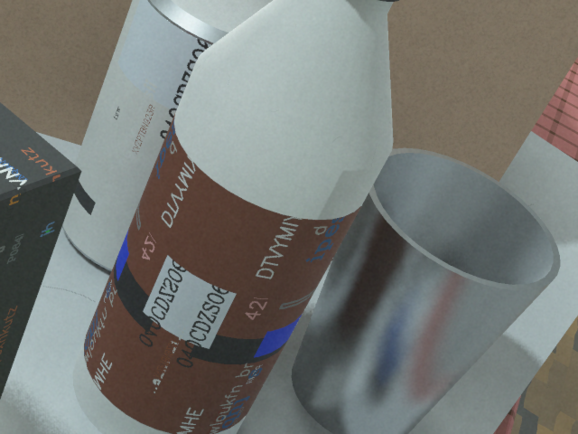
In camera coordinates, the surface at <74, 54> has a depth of 0.48 m.
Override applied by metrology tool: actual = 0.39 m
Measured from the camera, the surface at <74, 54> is 0.39 m away.
